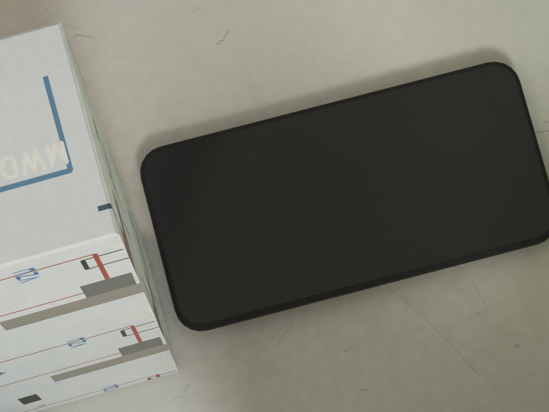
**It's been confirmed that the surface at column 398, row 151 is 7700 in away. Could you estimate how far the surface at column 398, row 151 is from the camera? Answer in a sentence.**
7700 in can't be right. It looks like about 35 in.

